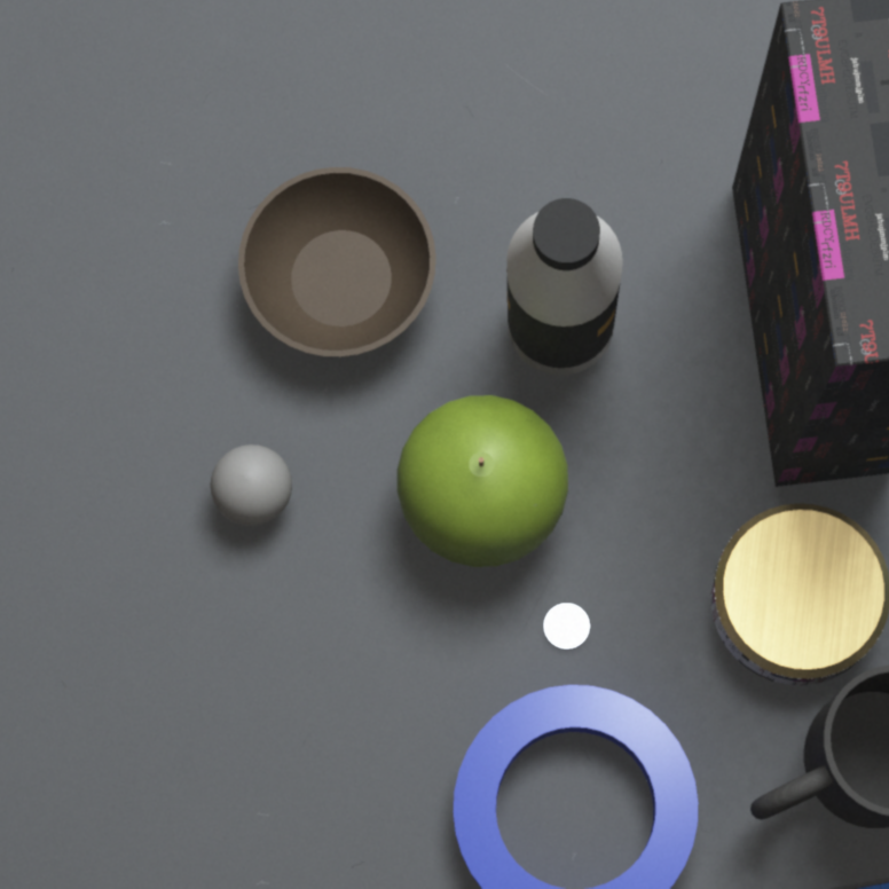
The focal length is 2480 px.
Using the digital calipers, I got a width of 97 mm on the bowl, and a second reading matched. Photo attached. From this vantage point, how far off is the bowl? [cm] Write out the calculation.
True size ≈ 9.7 cm (given)
Edge pixels: (238, 261), (434, 261)
Size in pixels = 434 − 238 = 196 px
Distance from the camera = focal length × true size / size in pixels = 2480 × 9.7 / 196 = 122.7 cm
